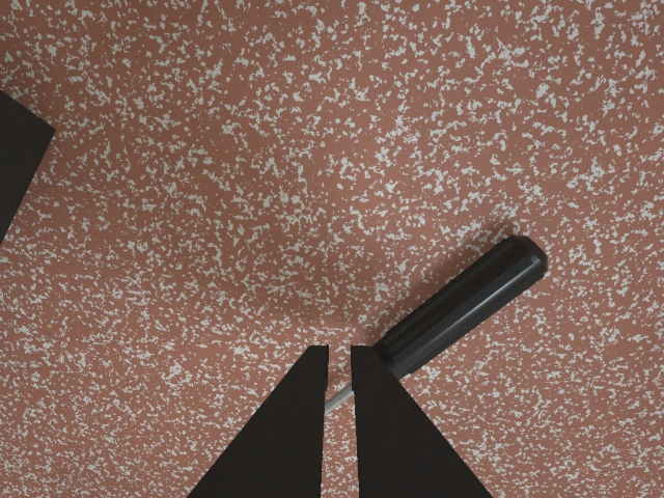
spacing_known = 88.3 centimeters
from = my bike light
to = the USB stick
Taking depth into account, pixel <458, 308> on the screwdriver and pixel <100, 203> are 13.8 centimeters apart.
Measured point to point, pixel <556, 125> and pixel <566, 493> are 17 centimeters apart.
